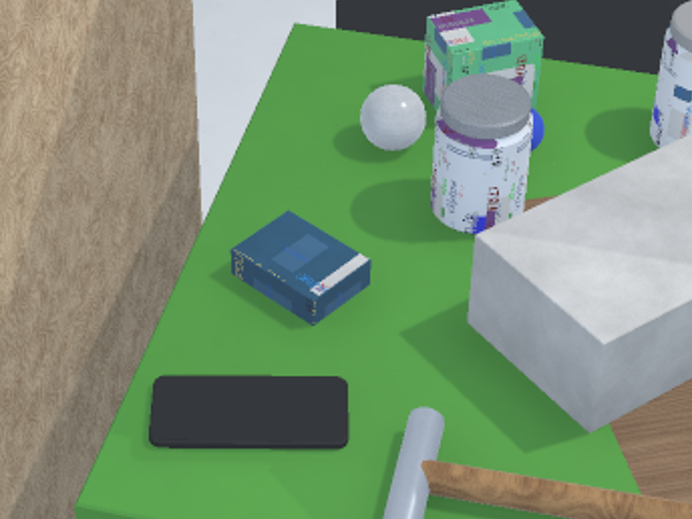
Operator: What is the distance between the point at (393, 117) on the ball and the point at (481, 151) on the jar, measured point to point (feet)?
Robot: 0.4 feet
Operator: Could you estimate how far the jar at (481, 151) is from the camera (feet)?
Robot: 4.9 feet
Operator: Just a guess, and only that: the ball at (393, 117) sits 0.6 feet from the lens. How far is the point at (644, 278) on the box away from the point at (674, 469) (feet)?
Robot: 0.5 feet
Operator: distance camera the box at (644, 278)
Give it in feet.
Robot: 4.5 feet
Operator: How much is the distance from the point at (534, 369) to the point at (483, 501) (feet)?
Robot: 0.5 feet
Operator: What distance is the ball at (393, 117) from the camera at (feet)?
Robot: 5.2 feet
